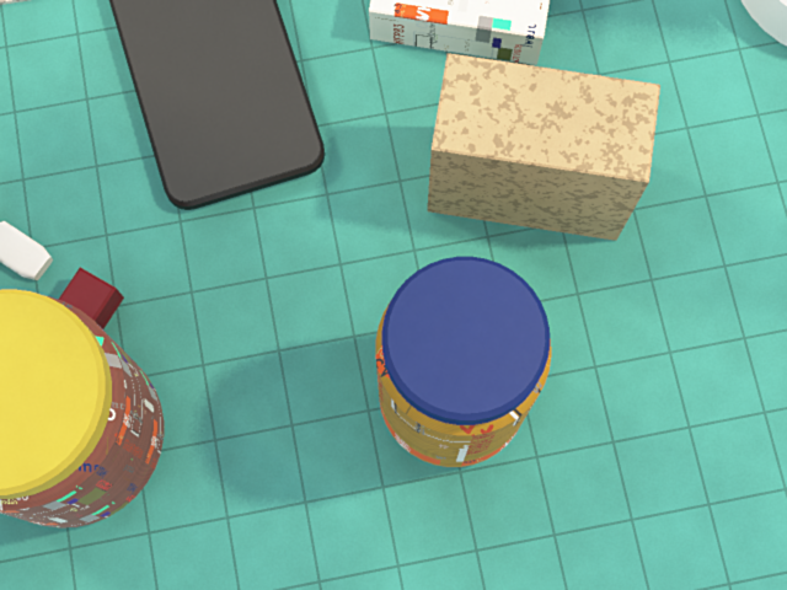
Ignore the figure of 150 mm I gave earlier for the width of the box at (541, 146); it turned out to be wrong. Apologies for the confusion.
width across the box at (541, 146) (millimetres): 83
